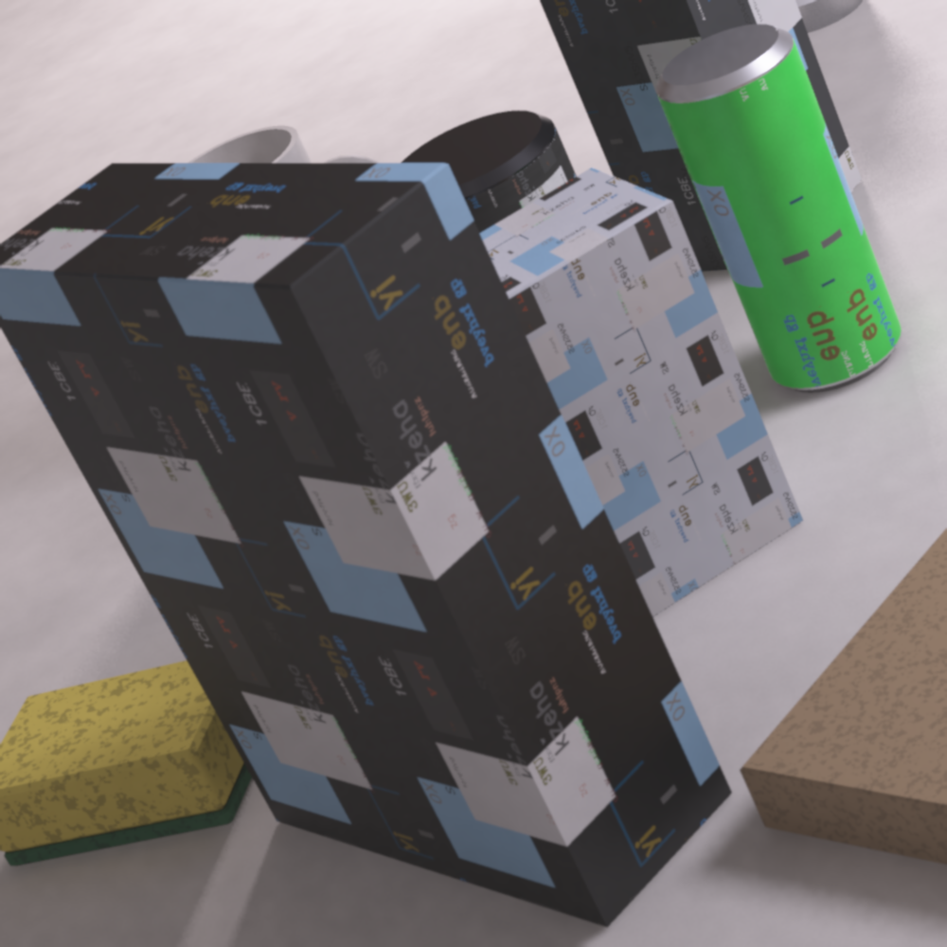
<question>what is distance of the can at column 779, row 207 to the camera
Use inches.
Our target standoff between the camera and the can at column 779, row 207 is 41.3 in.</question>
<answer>36.5 in</answer>
